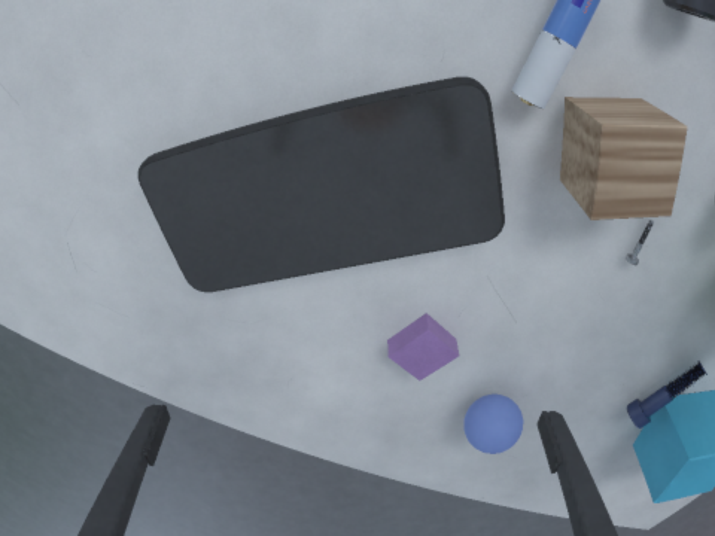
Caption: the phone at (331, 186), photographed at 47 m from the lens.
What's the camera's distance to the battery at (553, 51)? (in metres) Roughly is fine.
0.15 m
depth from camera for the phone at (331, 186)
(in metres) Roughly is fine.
47 m can't be right. It looks like about 0.19 m.
